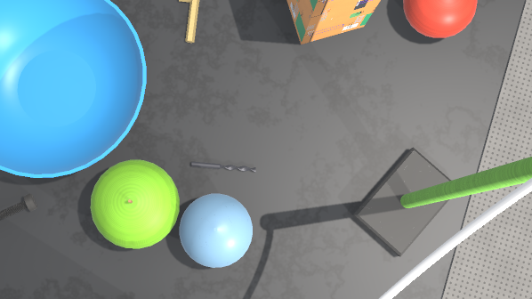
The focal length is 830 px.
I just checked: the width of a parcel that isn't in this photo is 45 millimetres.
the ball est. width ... 60 millimetres
